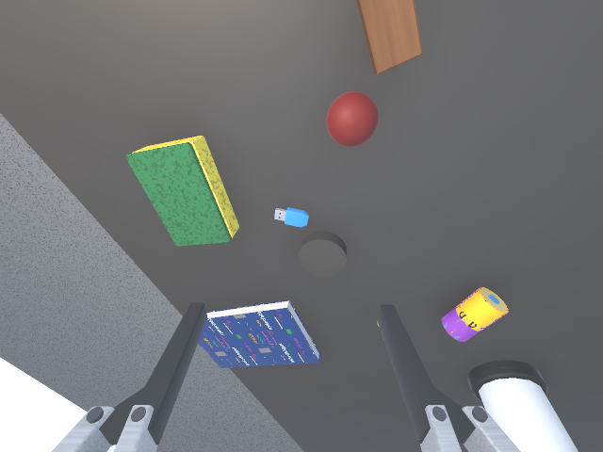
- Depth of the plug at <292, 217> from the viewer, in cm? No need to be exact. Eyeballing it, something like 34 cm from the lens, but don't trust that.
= 27
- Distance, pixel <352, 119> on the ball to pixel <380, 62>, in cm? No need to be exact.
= 4
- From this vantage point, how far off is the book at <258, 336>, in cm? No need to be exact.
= 39
